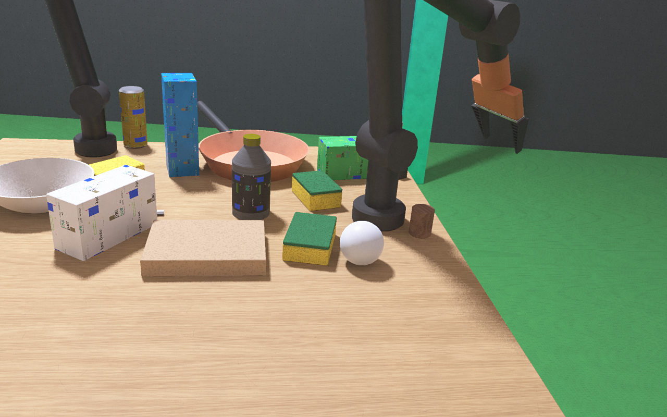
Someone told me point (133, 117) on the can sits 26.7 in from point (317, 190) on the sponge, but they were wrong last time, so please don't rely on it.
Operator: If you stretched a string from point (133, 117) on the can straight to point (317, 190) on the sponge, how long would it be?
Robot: 19.5 in
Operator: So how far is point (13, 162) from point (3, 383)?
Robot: 22.3 in
